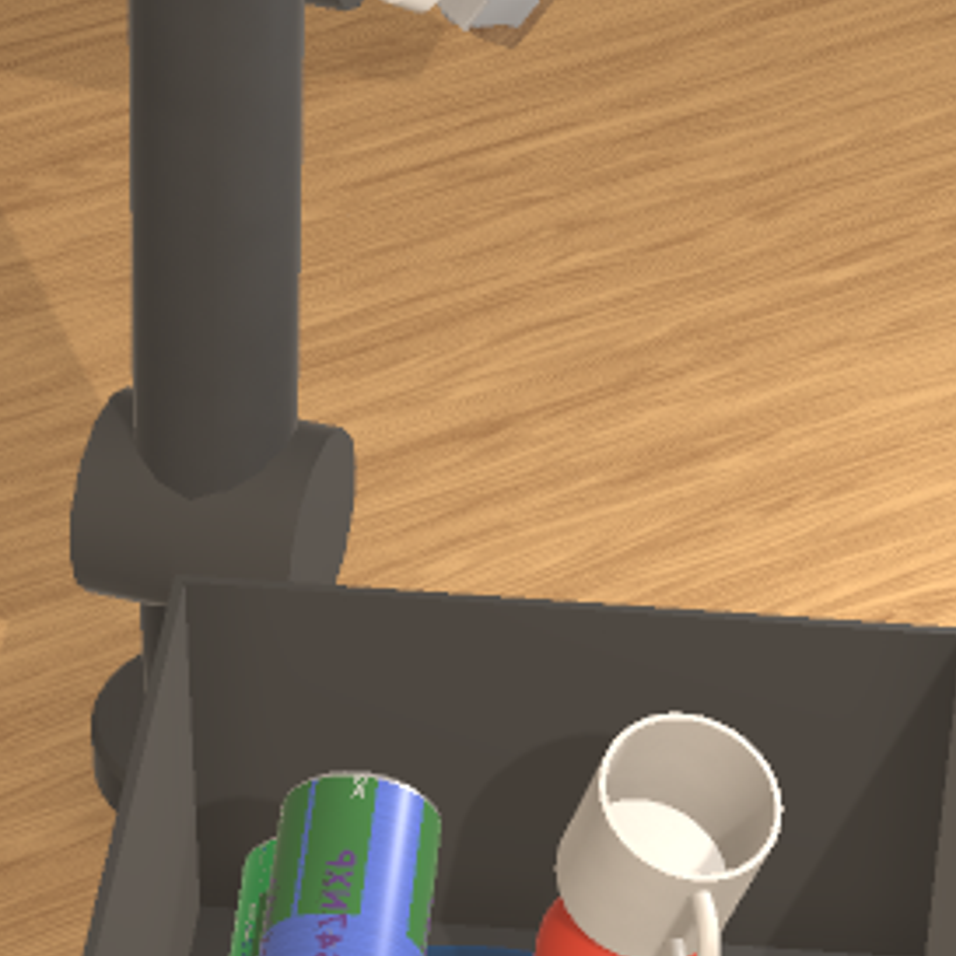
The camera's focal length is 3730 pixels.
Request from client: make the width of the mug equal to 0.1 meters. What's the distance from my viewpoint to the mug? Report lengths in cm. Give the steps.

True size ≈ 8.2 cm
Edge pixels: (583, 800), (749, 883)
Size in pixels = √((749 - 583)² + (883 - 800)²) = 186 px
Depth = focal length · true size / size in pixels = 3730 · 8.2 / 186 = 164.4 cm
